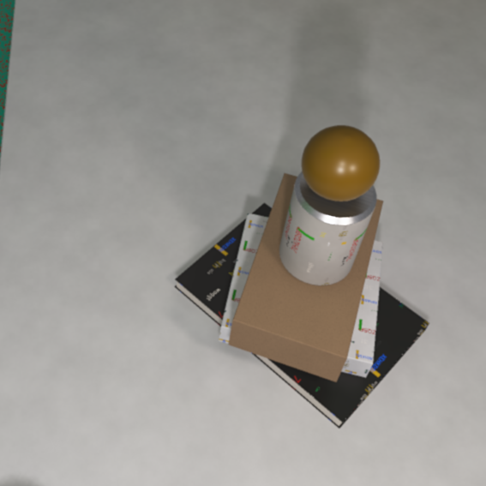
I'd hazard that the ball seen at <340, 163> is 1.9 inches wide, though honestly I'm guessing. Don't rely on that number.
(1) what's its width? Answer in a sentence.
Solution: Measured across, the ball seen at <340, 163> comes to 2.5 inches.
